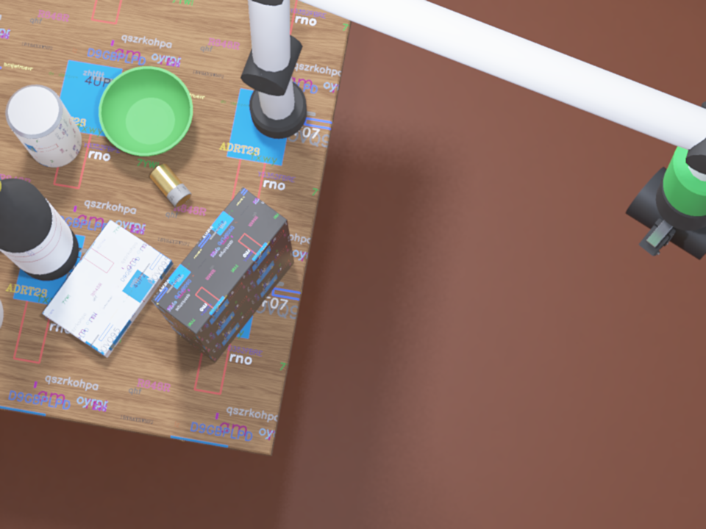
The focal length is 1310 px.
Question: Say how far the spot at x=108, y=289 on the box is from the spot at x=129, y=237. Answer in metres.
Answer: 0.07 m

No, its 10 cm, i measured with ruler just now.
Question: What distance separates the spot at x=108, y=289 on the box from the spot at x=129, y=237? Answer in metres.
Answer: 0.1 m

